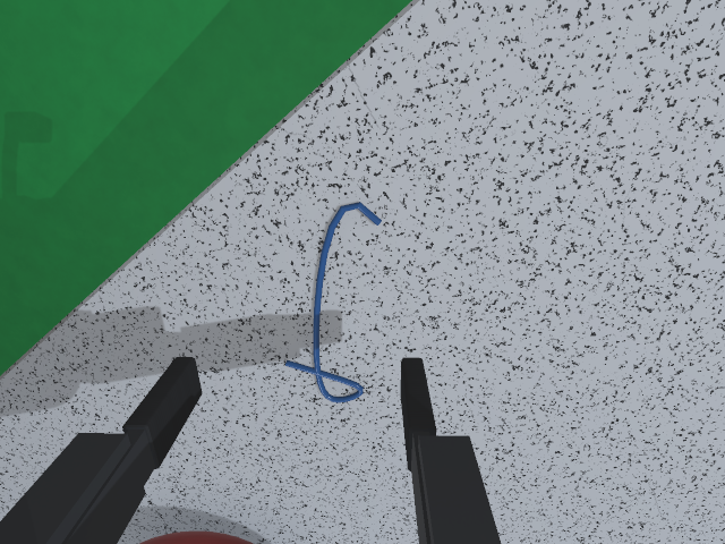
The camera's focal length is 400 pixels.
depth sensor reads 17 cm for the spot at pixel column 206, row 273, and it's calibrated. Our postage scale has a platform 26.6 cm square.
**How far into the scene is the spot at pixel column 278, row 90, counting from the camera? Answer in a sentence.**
The camera is 79.2 cm from the spot at pixel column 278, row 90.

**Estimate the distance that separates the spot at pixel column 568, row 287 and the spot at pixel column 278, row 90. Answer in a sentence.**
It comes to 77.1 cm.

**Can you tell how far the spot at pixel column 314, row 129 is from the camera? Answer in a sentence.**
The depth is 14.2 cm.

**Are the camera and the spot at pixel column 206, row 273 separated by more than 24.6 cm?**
No.

